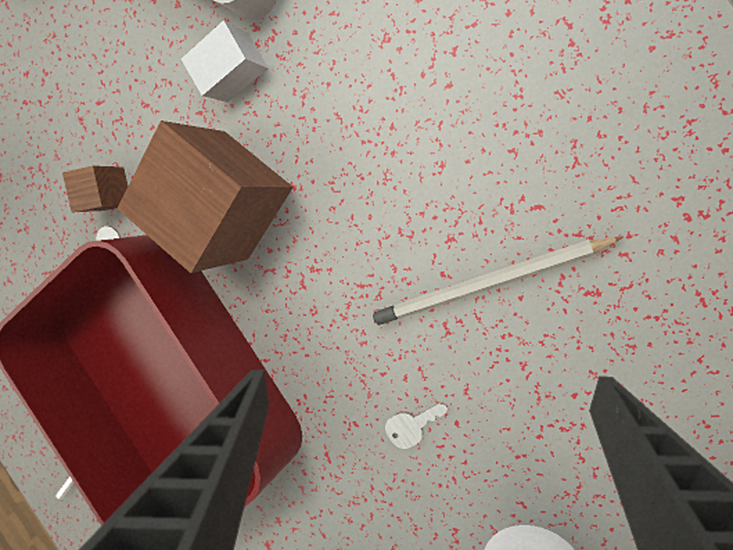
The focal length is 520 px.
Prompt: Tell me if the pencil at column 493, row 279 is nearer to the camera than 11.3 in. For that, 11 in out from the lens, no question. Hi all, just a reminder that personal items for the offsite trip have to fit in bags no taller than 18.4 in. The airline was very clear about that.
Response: Yes

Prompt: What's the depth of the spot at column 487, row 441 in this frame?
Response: 11.9 in

